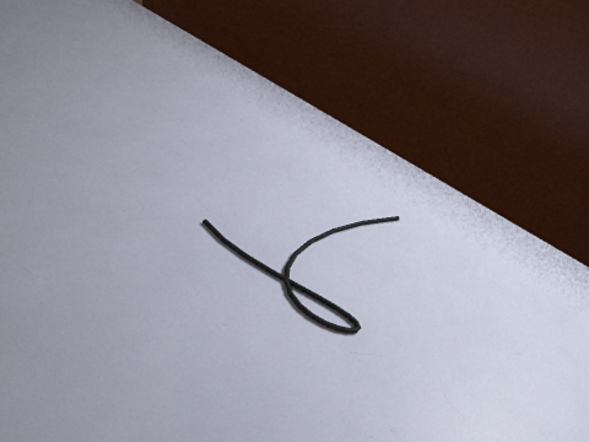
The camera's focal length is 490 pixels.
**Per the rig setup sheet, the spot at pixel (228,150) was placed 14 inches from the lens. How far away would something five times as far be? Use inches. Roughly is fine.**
70 inches

